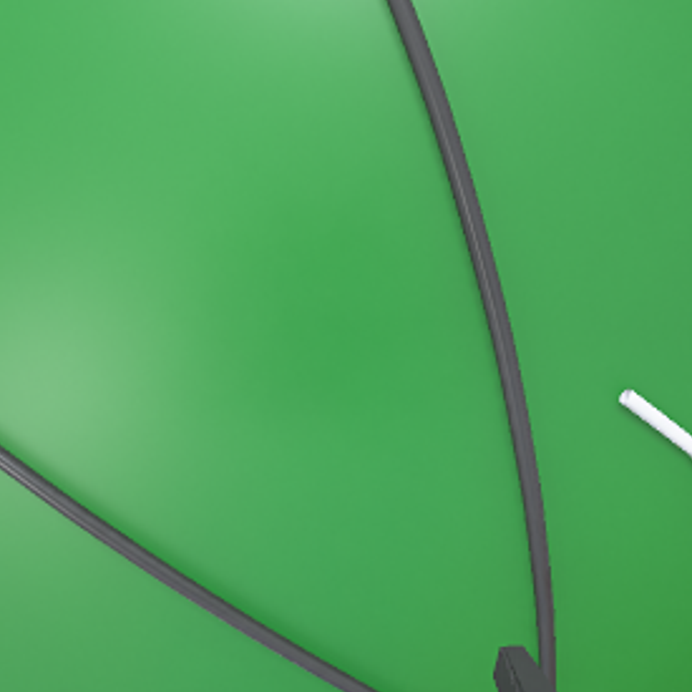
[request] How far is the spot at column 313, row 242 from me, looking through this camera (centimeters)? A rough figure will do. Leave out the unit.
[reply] 20
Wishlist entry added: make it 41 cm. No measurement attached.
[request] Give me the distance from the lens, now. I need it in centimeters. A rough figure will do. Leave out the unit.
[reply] 20
